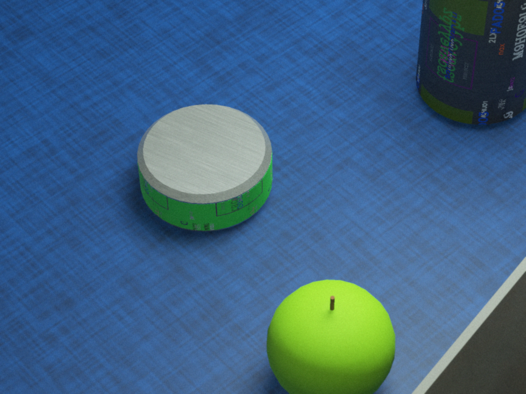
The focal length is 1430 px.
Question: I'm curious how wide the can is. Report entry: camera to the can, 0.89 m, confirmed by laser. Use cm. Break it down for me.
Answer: Depth ≈ 89.0 cm (as stated)
Edges: (138, 167), (272, 167)
Size in pixels = 272 − 138 = 134 px
Physical size = depth × size in pixels ÷ focal length = 89.0 × 134 ÷ 1430 = 8.3 cm
